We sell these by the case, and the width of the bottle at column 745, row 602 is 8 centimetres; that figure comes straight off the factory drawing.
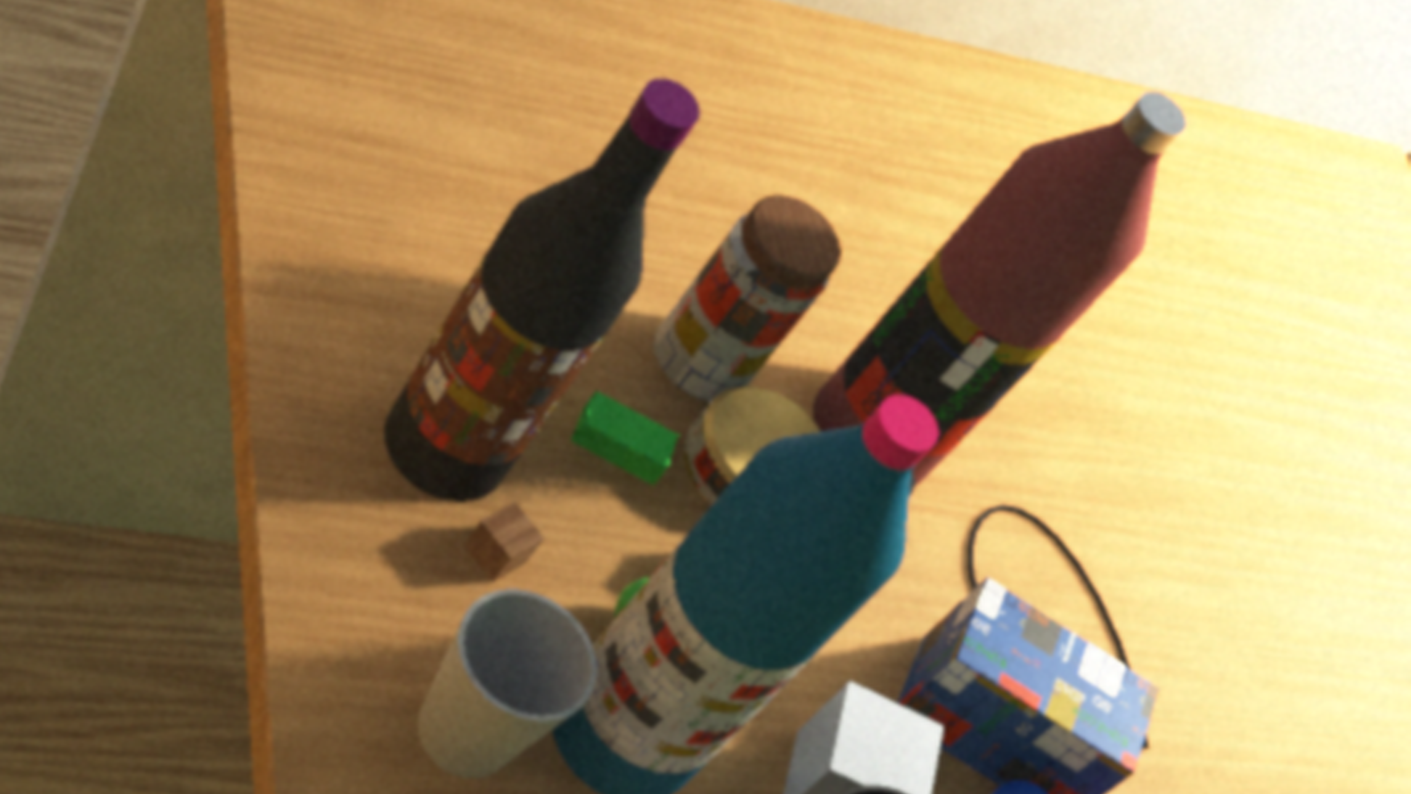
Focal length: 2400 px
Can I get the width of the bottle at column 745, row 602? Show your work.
Actual size ≈ 8.0 cm (given)
Answer: 8.0 cm
